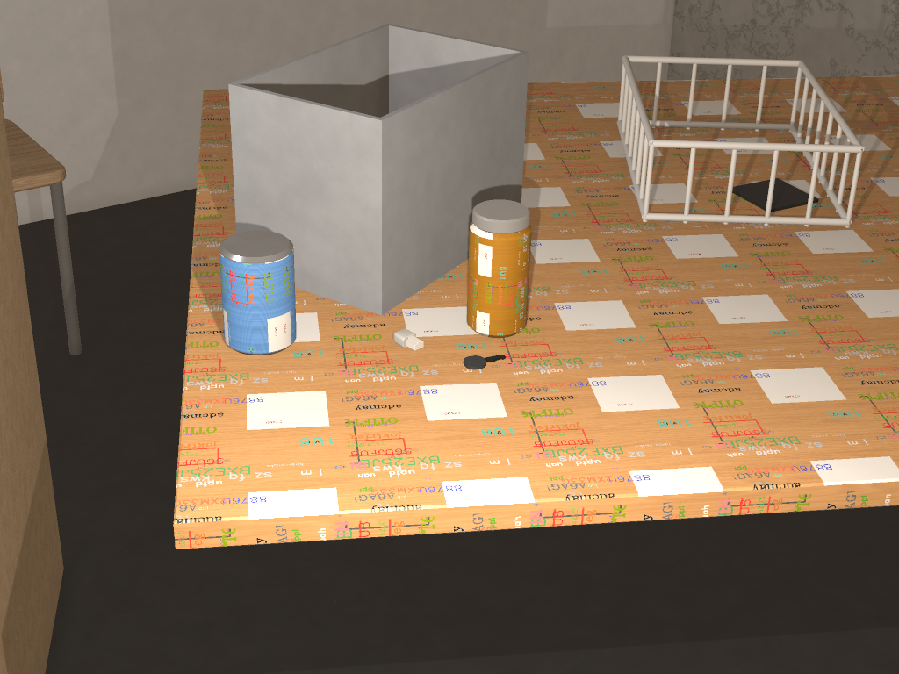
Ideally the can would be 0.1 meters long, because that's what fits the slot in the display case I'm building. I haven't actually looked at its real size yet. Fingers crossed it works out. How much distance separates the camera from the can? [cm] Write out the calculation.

Physical span: about 12.5 cm
Endpoints: (255, 230), (260, 354)
Span in the image = sqrt((260 - 255)^2 + (354 - 230)^2) = 124 px
Focal length: about 1400 px
Depth = focal length * physical span / span in the image = 1400 * 12.5 / 124 = 141.1 cm
